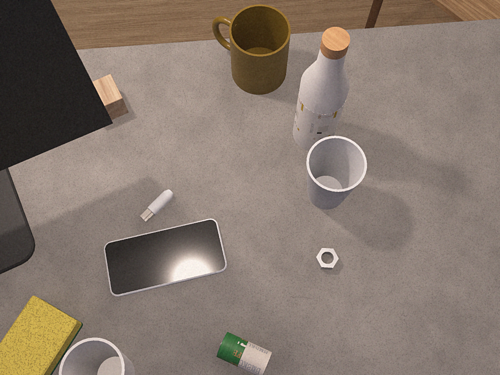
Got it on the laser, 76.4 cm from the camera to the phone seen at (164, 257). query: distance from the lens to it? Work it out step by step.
Distance ≈ 76.4 cm (your figure)
No estimate is needed, so the answer is 76.4 cm.
